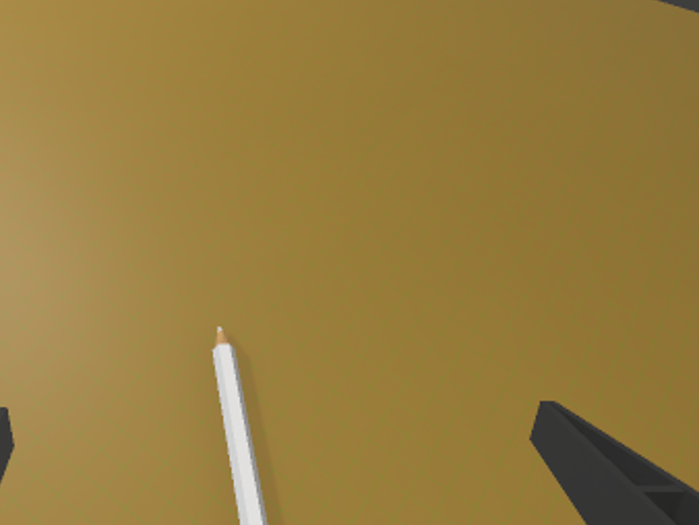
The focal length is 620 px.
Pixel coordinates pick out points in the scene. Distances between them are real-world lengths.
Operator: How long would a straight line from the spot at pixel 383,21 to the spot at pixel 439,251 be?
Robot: 7.5 in.
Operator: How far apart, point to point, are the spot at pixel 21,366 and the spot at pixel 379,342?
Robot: 4.9 in.
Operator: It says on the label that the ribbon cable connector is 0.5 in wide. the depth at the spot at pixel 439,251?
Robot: 10.4 in.
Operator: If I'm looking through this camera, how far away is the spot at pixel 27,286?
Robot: 8.3 in.
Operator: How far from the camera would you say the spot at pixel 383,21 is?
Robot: 15.6 in.
